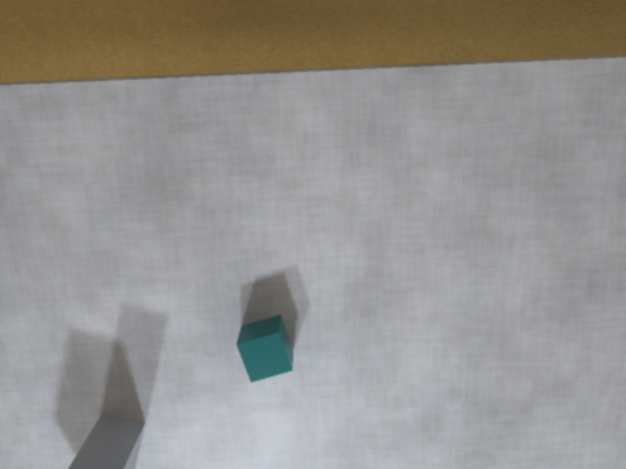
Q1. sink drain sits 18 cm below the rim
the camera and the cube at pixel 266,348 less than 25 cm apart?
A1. no

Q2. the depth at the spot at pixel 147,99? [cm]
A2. ~37 cm

